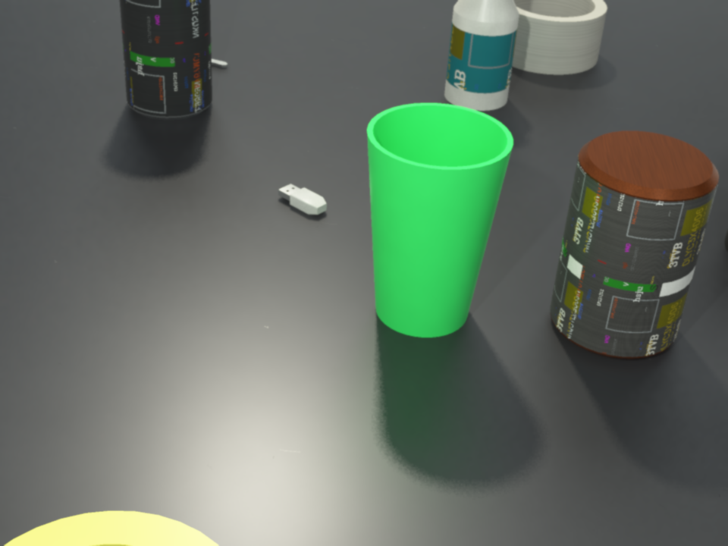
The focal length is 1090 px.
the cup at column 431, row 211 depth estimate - 56.2 cm
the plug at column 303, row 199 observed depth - 72.3 cm
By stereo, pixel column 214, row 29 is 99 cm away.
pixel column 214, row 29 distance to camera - 99 cm
